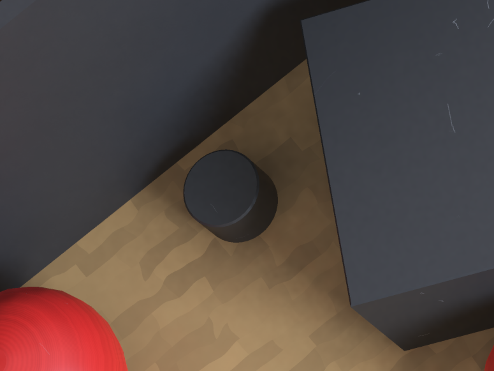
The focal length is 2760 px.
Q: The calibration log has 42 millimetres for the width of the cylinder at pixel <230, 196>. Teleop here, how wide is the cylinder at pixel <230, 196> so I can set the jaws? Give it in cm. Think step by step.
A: Actual span: about 4.2 cm (as stated)
There's nothing to calculate: the width is 4.2 cm.
